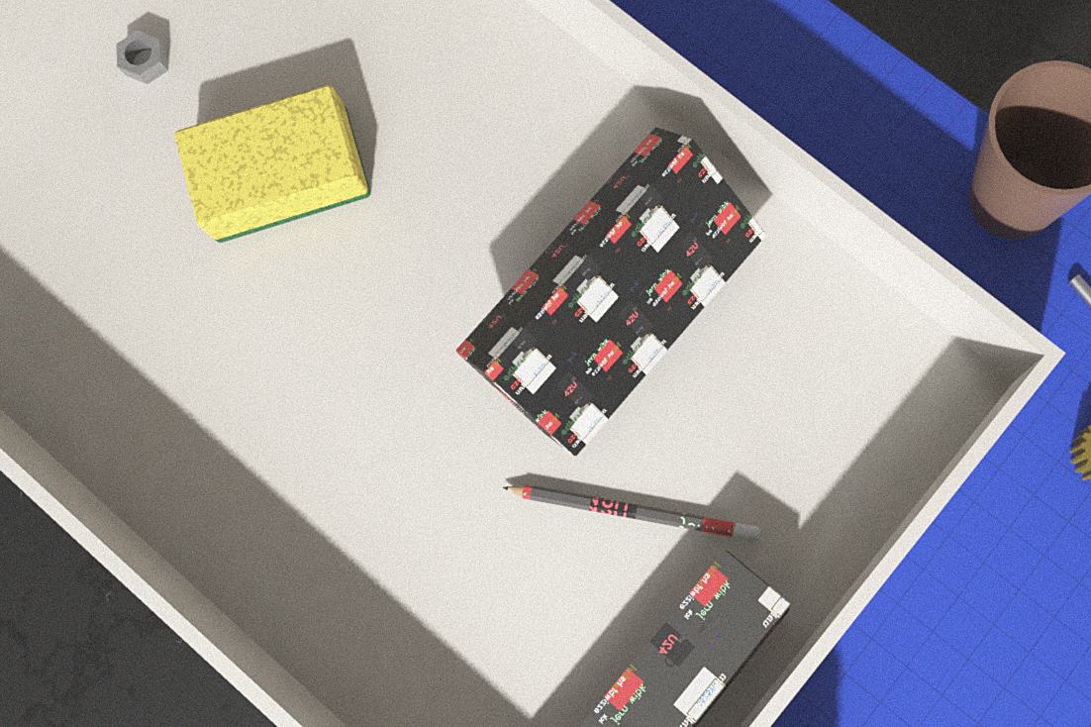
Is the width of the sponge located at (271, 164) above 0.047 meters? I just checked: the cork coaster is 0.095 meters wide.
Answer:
yep
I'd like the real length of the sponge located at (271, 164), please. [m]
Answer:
0.098
